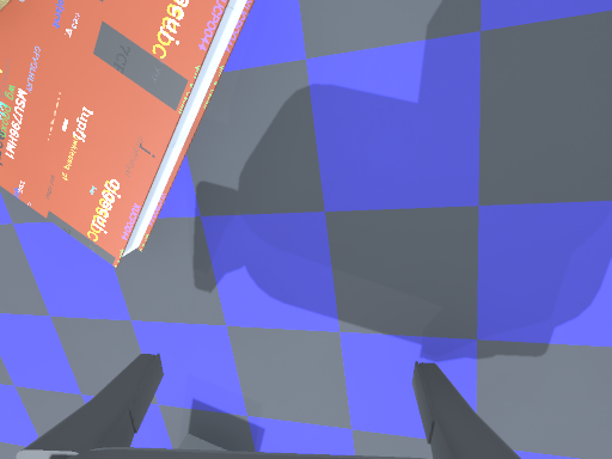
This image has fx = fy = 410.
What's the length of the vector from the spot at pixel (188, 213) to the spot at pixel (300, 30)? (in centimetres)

8.3 cm

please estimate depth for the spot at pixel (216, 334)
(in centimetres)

18.8 cm

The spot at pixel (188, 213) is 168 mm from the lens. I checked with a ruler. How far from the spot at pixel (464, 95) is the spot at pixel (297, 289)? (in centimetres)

9.4 cm

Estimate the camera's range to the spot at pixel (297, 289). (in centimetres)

16.7 cm

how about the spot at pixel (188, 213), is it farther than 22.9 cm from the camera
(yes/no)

no

